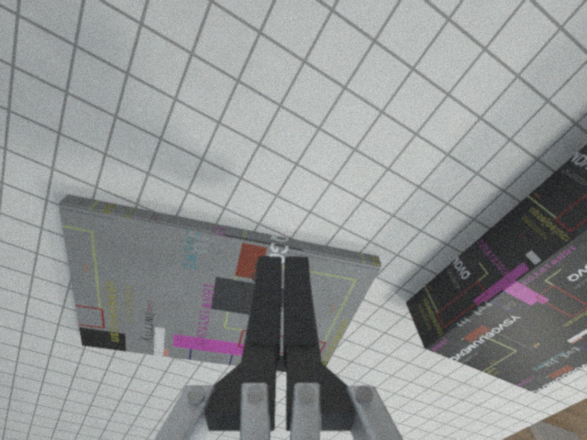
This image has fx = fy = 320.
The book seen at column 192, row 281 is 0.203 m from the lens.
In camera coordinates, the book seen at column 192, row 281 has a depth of 0.203 m.
